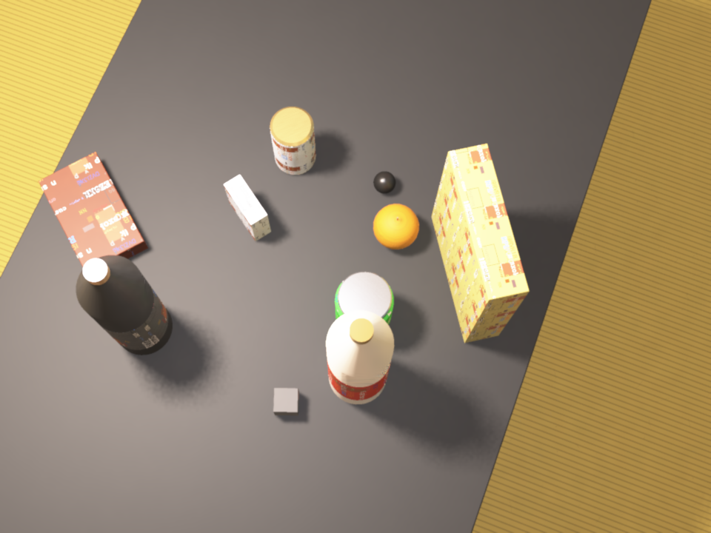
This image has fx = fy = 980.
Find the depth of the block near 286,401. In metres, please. 1.44
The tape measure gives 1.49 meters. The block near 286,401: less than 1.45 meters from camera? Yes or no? no
